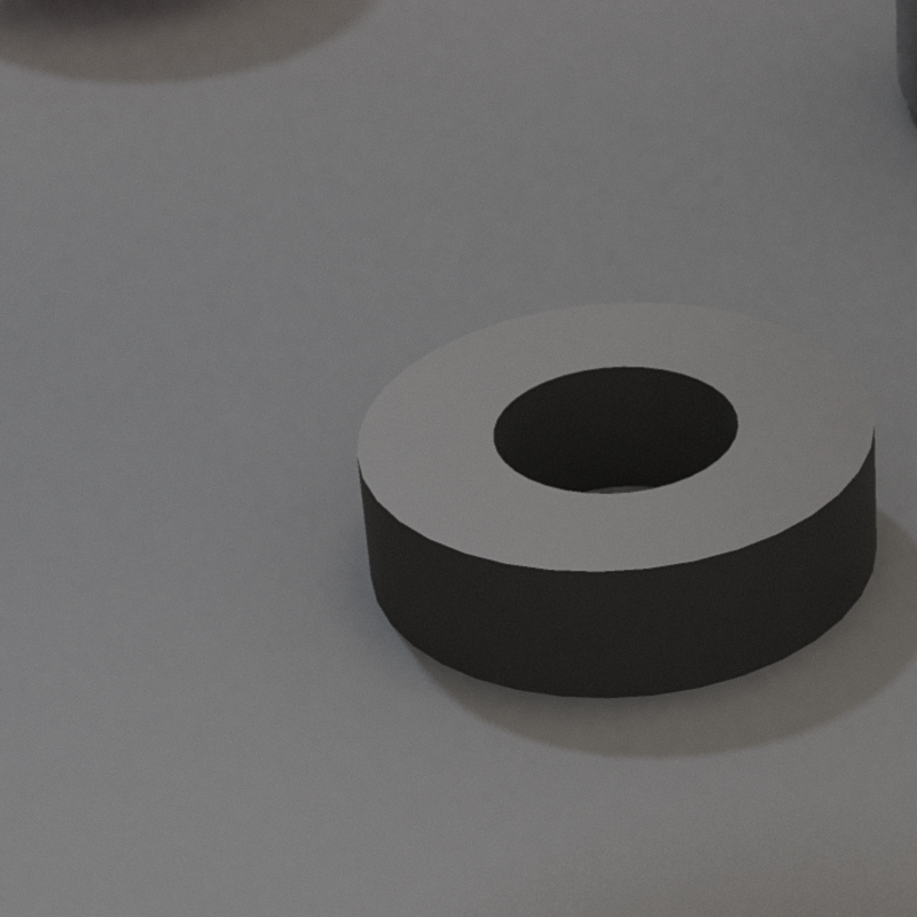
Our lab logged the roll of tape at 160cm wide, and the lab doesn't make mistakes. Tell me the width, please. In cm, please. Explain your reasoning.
160cm can't be right, so I'll go by the picture.
Depth ≈ 43.9 cm
Edges: (364, 509), (875, 491)
Size in pixels = √((875 − 364)² + (509 − 491)²) = 511 px
Focal length ≈ 3430 px
Actual size = depth × size in pixels / focal length = 43.9 × 511 / 3430 = 6.5 cm
